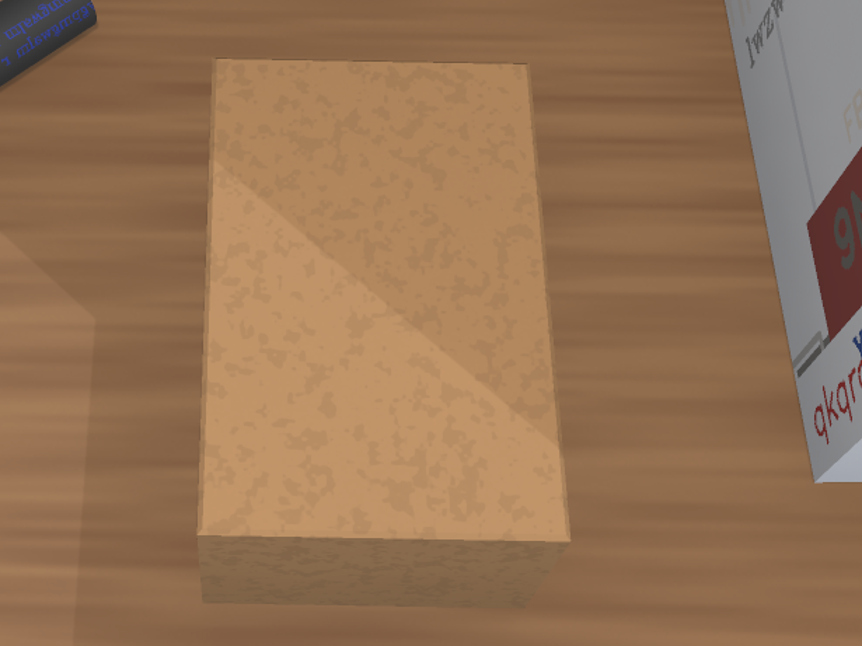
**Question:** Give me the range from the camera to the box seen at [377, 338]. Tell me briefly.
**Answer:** About 9.5 inches.

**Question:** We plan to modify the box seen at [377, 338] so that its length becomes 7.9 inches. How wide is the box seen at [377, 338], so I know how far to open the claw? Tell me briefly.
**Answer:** Maybe 2.2 inches.

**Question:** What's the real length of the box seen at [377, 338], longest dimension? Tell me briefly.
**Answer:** Roughly 3.6 inches.

